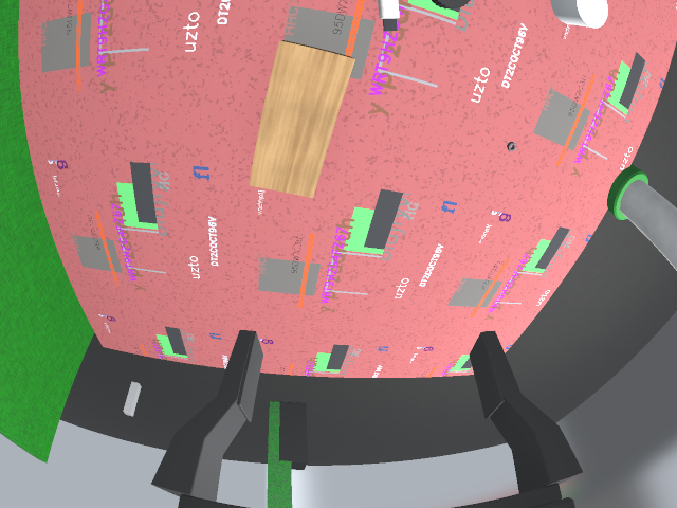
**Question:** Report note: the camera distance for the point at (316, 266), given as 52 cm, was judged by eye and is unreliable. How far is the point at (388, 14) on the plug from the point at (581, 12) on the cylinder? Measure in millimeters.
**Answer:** 194 mm

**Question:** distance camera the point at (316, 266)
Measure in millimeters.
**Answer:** 410 mm

